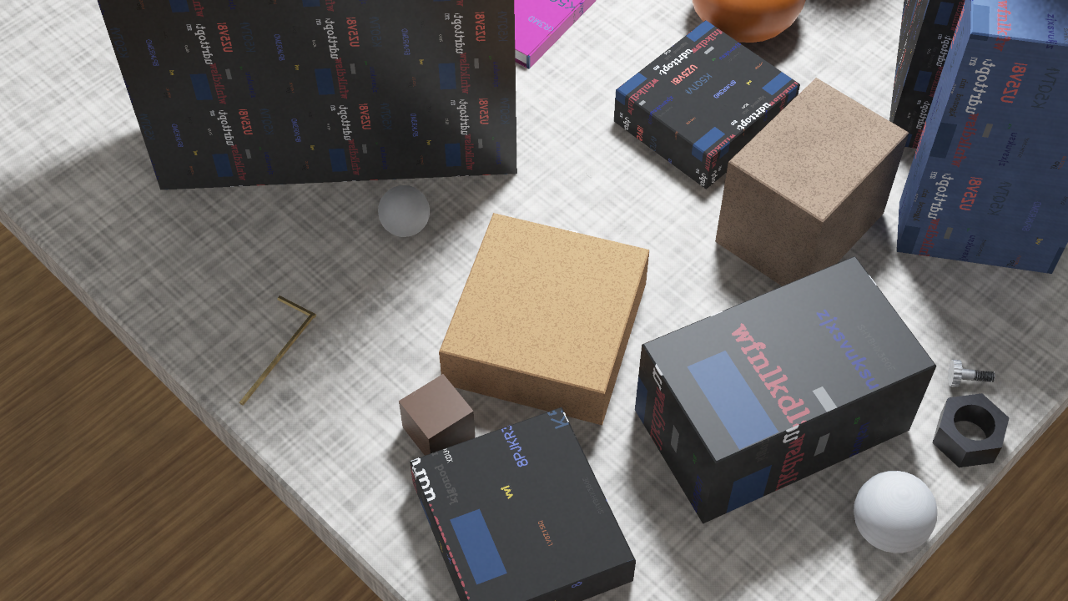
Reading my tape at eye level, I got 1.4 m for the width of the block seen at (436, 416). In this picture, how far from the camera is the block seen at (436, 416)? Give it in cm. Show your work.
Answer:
1.4 m can't be right, so I'll go by the picture.
True size ≈ 3.4 cm
Opposite edges: (409, 435), (465, 401)
Apparent size = √((465 − 409)² + (435 − 401)²) = 66 px
Focal length ≈ 1490 px
Depth = focal length × true size / apparent size = 1490 × 3.4 / 66 = 76.8 cm
